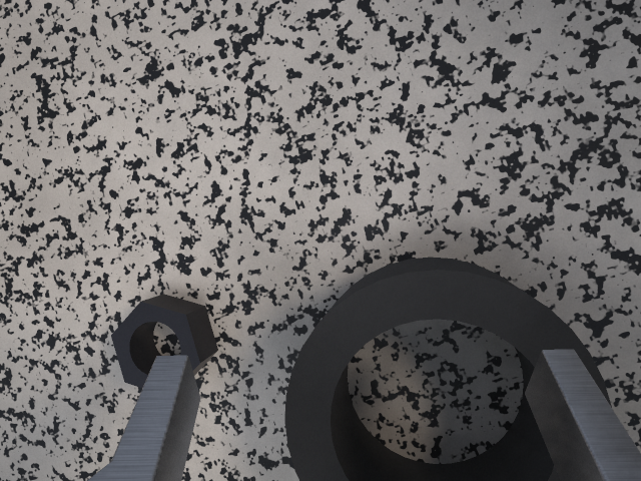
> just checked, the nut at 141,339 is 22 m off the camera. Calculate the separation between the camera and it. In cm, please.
I think there's been a mix-up: it looks like 22.1 centimetres, not 22 m.
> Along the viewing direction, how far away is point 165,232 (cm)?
Estimated at 22.8 centimetres.
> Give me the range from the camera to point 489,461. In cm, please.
19.7 centimetres, roughly.
